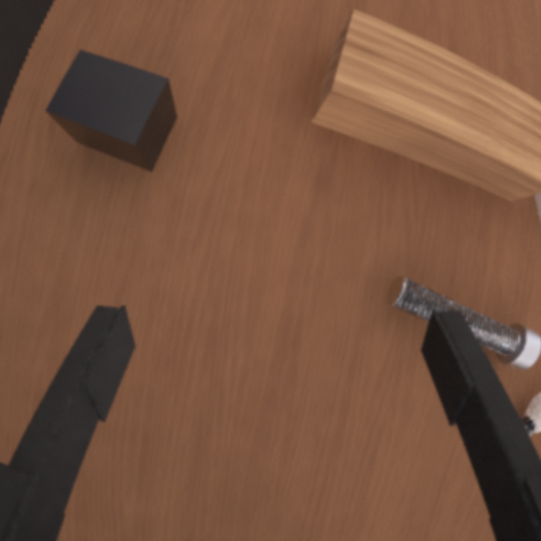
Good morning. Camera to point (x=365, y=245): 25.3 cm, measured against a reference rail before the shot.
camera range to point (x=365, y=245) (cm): 25.3
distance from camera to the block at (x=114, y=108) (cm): 17.9
